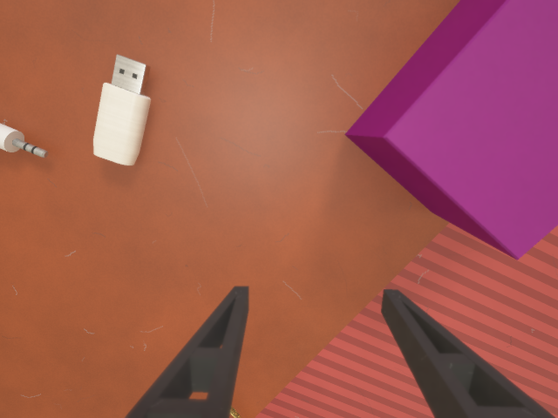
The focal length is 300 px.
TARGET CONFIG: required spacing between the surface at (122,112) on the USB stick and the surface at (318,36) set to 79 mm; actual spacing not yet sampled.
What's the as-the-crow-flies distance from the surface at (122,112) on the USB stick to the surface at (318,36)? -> 86 mm
